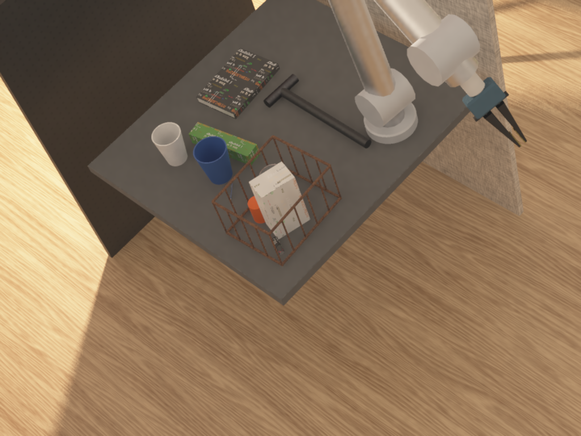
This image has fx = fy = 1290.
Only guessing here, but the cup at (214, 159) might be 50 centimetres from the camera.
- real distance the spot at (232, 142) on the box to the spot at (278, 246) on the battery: 35 centimetres.
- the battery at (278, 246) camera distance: 316 centimetres.
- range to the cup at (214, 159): 335 centimetres.
